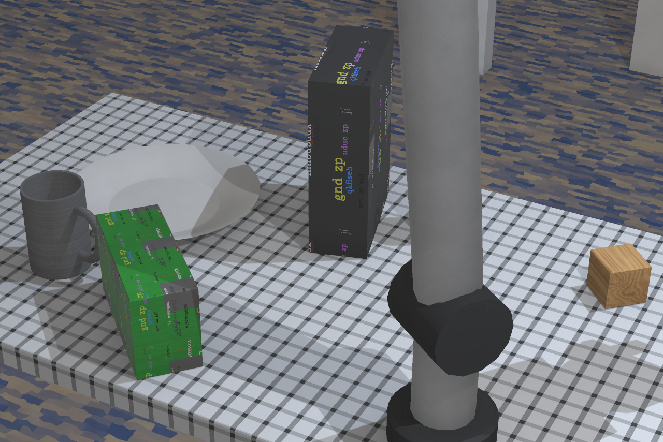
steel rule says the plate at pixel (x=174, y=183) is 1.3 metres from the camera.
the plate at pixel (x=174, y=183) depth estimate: 1.3 metres
